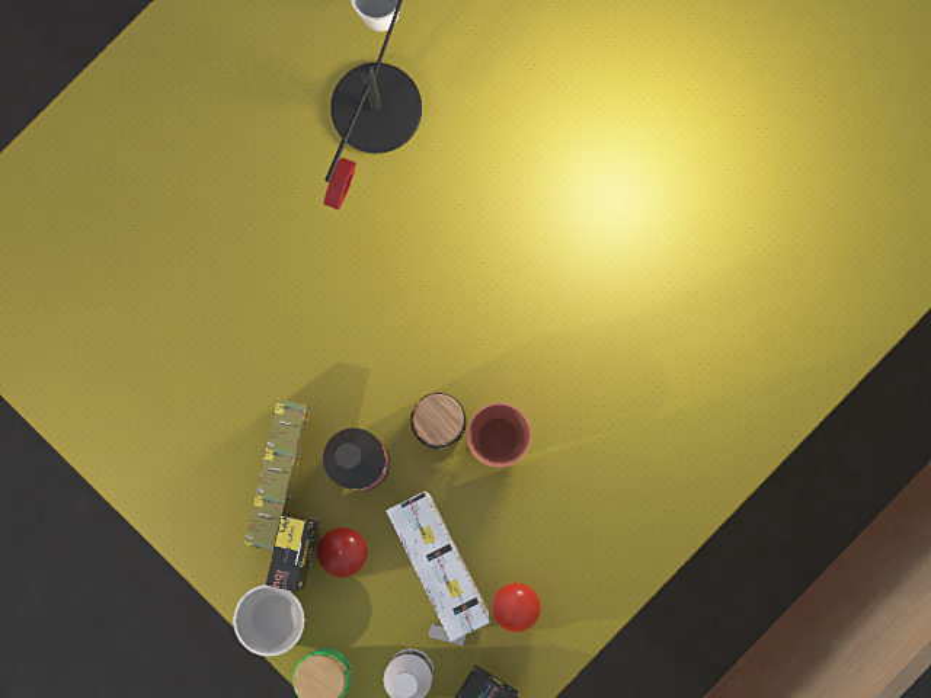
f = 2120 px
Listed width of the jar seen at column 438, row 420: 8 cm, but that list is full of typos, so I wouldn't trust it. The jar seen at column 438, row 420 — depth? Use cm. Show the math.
Actual size: about 6.9 cm
Edges: (410, 420), (464, 420)
Size in the image = 464 - 410 = 54 px
Distance = focal length * actual size / size in the image = 2120 * 6.9 / 54 = 270.9 cm
